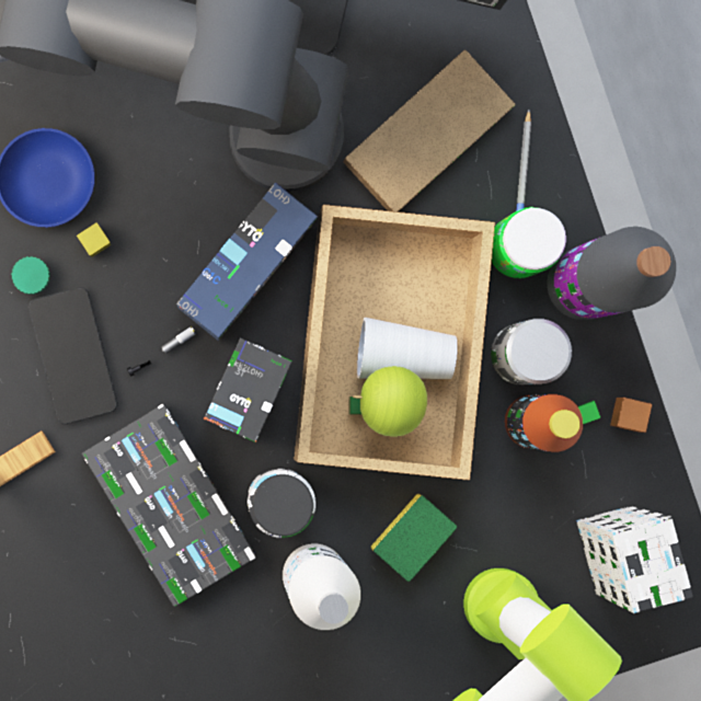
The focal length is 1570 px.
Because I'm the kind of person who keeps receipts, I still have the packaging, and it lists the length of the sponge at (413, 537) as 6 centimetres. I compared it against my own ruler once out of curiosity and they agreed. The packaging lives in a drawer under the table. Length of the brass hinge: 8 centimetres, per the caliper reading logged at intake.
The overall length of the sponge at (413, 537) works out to 6 centimetres.
